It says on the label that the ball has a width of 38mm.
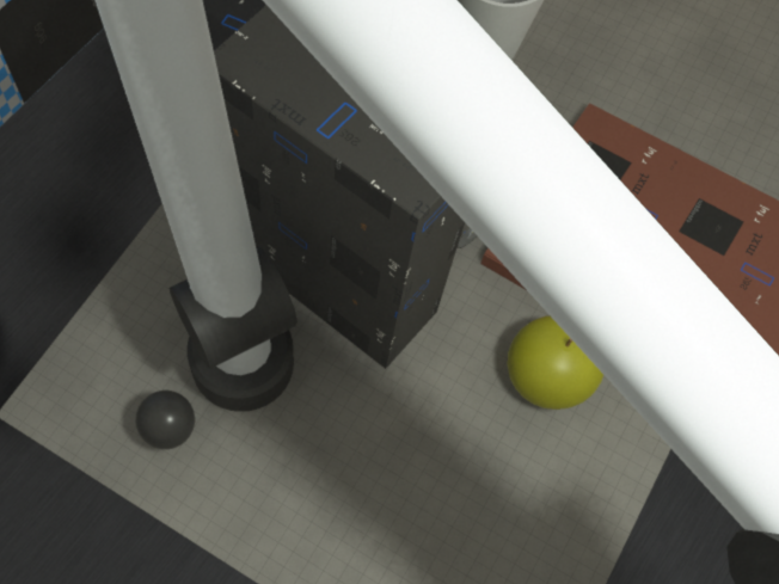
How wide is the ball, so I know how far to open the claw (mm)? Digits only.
38
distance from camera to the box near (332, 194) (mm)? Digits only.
504
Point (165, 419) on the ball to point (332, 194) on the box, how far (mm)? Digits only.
191
